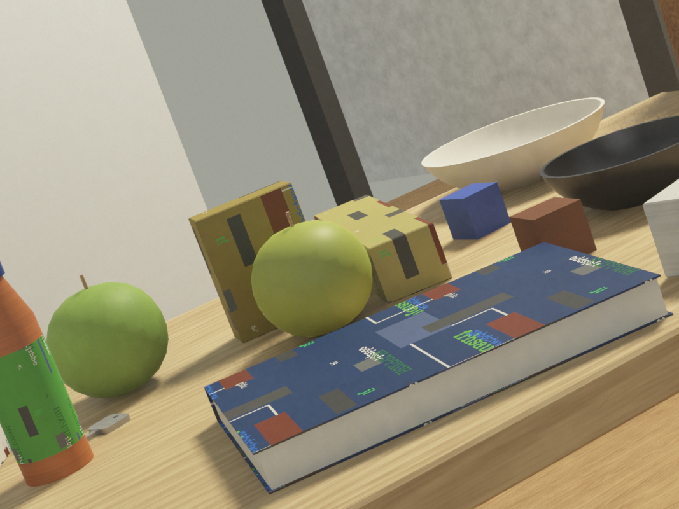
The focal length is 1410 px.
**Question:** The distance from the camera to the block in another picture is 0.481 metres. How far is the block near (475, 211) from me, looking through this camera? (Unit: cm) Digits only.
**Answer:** 101.5

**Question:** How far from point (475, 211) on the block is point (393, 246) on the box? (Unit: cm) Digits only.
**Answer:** 11.2

